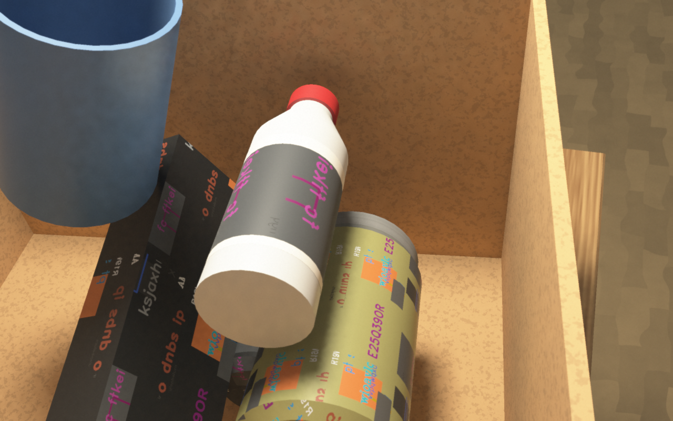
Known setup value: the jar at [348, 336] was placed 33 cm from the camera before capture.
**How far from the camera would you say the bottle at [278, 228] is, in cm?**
The camera is 30.4 centimetres from the bottle at [278, 228].

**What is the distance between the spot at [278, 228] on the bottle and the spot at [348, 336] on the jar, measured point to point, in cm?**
6.6 centimetres

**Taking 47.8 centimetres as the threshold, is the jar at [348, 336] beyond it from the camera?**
No.

